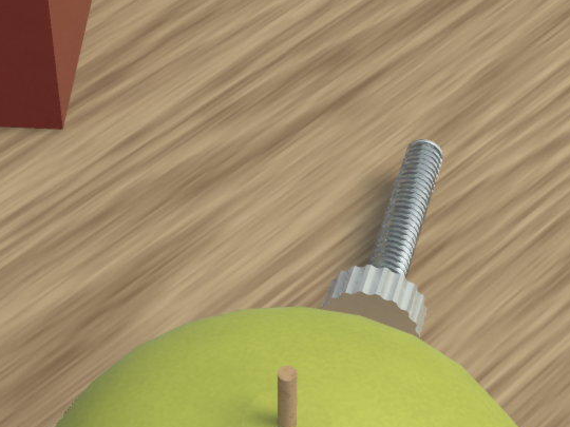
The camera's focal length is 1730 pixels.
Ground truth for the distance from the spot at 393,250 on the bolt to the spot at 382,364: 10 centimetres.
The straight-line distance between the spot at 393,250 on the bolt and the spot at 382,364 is 10 centimetres.
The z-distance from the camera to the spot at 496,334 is 33.6 centimetres.
